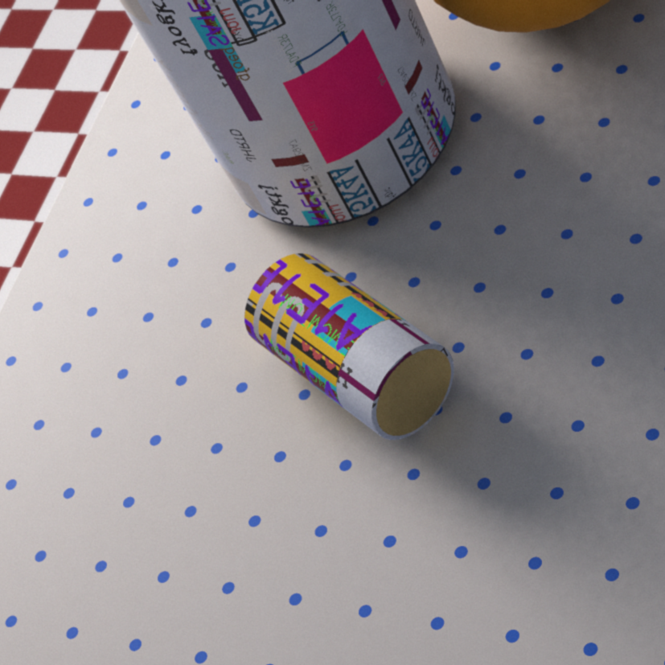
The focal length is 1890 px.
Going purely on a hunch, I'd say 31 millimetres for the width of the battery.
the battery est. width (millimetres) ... 25
